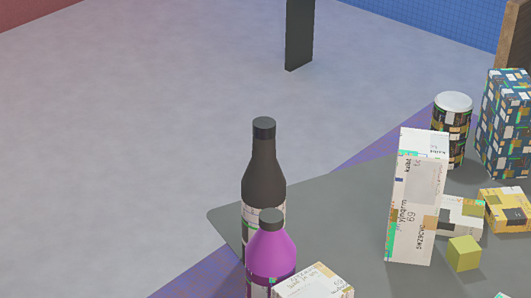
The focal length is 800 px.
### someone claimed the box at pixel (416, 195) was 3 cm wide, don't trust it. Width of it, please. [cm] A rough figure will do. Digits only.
7

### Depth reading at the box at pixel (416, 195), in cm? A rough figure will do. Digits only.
110

